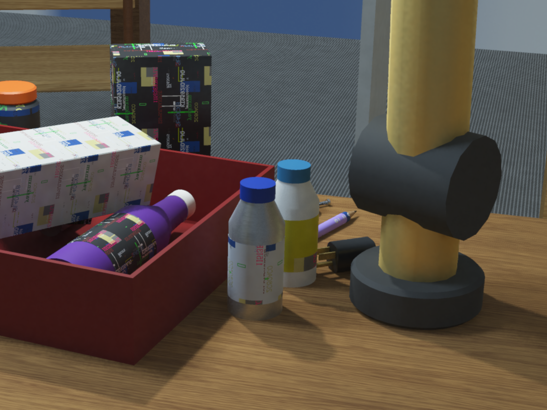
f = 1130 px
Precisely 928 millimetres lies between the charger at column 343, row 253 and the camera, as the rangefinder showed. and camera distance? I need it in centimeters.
92.8
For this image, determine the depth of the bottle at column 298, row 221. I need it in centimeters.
88.9
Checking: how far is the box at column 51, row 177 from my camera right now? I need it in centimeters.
86.2
